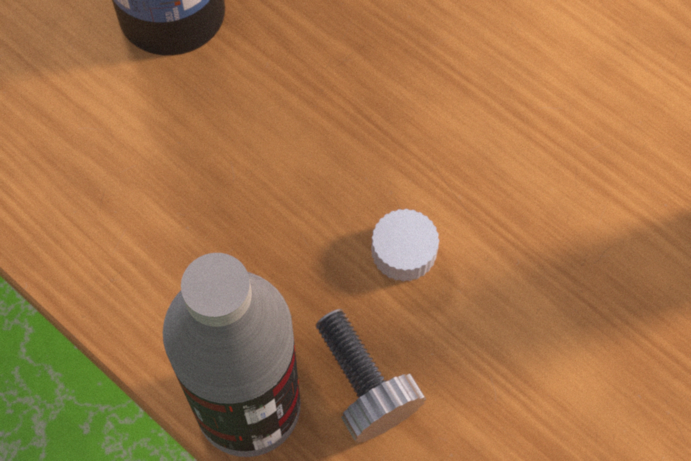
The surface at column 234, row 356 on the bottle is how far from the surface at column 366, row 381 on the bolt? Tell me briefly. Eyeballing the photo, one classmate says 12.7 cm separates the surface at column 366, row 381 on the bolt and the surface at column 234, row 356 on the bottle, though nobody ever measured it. 14.7 cm or so.
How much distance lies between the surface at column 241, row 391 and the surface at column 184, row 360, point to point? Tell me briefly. About 3.1 cm apart.
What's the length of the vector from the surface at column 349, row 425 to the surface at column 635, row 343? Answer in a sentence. I get 18.9 cm.
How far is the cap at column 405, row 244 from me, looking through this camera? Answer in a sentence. The cap at column 405, row 244 sits about 68.2 cm away.
